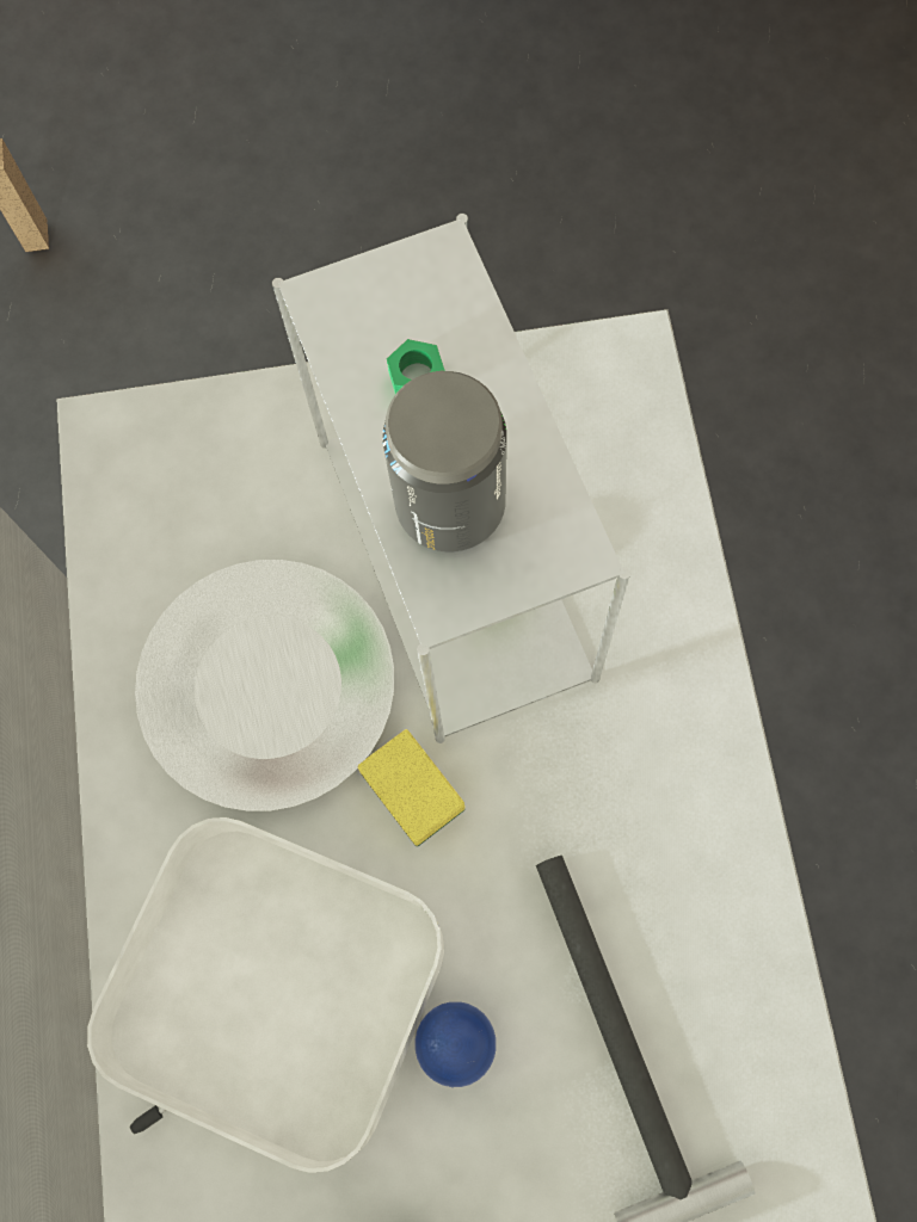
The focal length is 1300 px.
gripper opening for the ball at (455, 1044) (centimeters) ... 6.5
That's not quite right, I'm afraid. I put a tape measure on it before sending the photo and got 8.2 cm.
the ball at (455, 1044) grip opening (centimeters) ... 8.2
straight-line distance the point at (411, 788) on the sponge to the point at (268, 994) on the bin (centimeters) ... 26.7
